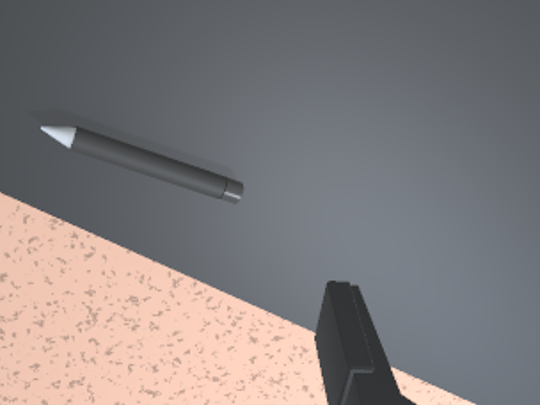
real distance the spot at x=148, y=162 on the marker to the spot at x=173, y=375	177 mm.
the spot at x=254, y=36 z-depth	348 mm.
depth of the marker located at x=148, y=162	351 mm.
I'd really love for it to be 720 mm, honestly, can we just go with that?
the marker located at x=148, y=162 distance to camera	351 mm.
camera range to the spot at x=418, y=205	428 mm.
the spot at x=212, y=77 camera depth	352 mm.
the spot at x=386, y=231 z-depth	431 mm.
